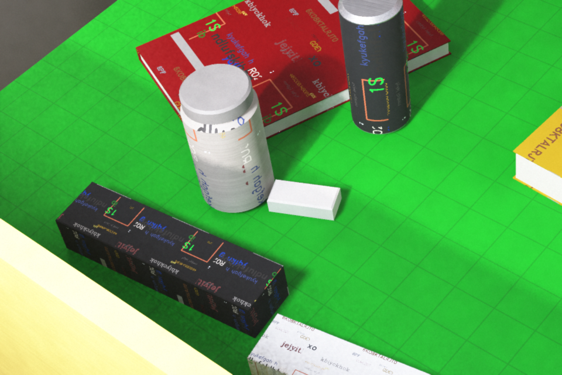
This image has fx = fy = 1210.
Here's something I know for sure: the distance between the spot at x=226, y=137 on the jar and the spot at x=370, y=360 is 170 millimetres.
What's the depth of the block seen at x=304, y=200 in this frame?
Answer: 797 millimetres.
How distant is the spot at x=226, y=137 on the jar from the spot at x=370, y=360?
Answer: 170 millimetres.
